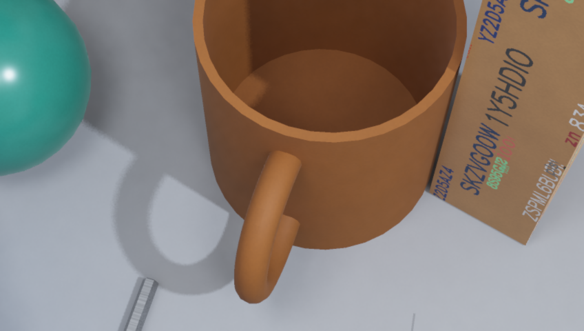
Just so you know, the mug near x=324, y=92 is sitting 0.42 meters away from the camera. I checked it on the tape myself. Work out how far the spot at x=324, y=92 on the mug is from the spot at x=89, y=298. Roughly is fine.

around 0.11 meters

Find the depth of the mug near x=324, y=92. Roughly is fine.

0.42 meters

